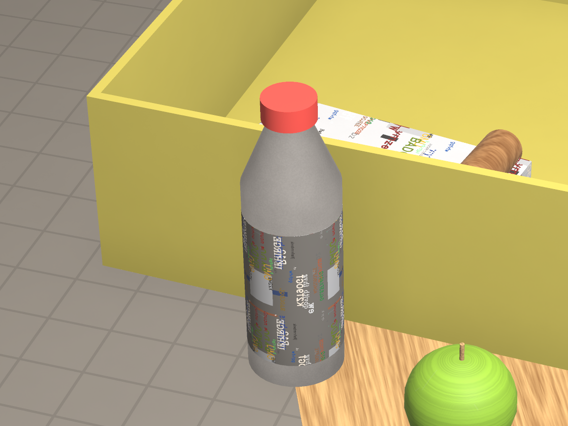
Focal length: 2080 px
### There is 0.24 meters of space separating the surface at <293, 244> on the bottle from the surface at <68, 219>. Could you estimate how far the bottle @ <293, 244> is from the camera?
1.096 meters.

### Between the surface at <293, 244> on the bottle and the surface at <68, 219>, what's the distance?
0.24 meters

